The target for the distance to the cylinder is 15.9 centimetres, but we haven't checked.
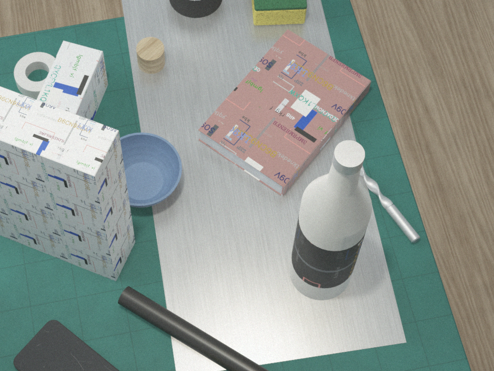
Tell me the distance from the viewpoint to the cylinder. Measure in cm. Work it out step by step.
True size ~ 3.7 cm
Edges: (136, 56), (164, 54)
Size in the image = sqrt((164 - 136)**2 + (56 - 54)**2) = 28 px
Focal length ~ 1060 px
Depth = focal length * true size / size in the image = 1060 * 3.7 / 28 = 140.1 cm
